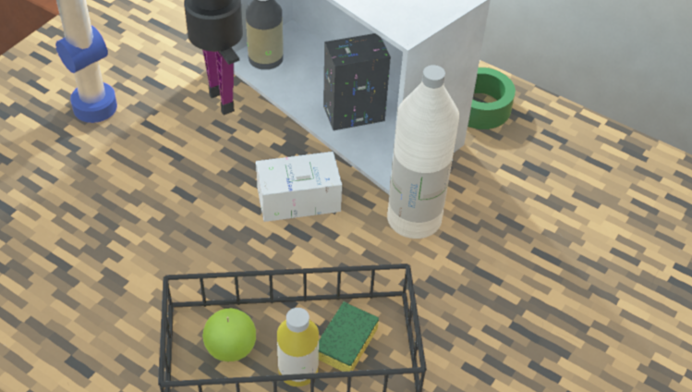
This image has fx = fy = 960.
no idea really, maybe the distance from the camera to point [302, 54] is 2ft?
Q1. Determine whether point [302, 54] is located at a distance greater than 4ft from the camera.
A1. yes

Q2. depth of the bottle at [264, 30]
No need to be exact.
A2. roughly 6ft

